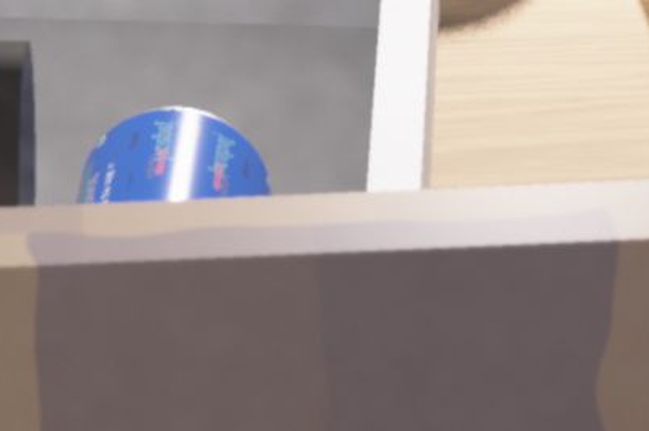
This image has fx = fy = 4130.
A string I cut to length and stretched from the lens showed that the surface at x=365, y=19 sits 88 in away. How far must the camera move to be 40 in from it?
48 in
